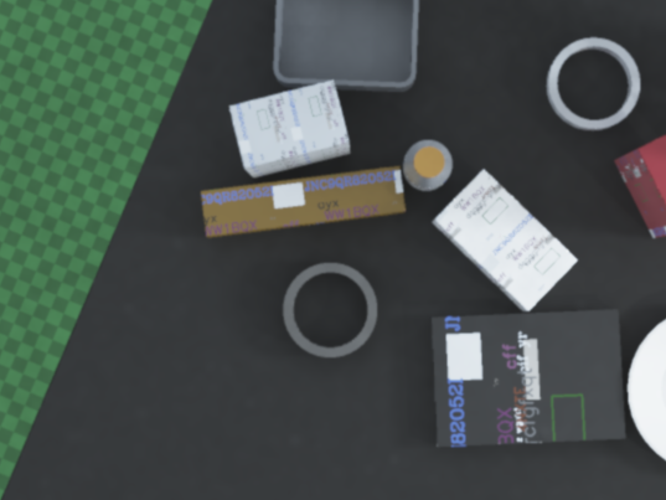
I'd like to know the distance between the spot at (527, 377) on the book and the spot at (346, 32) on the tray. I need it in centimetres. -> 40
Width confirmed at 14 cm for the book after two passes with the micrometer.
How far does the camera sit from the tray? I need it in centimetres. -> 220
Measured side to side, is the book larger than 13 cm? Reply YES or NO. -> YES
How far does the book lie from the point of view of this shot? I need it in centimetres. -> 215
